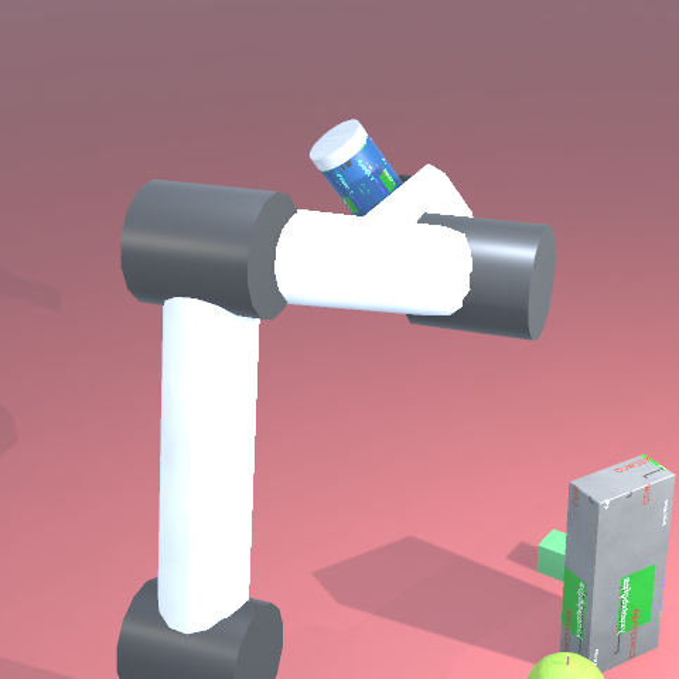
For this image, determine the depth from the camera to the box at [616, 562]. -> ~1069 mm
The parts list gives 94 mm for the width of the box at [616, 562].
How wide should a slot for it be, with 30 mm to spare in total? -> 124 mm
